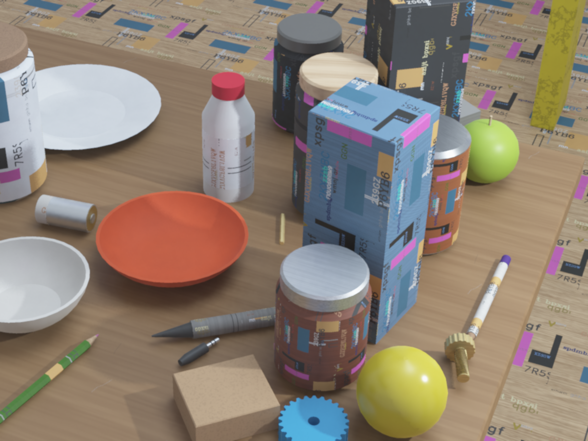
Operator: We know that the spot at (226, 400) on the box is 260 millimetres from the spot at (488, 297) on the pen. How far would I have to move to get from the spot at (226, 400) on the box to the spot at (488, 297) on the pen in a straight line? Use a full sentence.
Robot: The distance from the spot at (226, 400) on the box to the spot at (488, 297) on the pen is 260 millimetres.
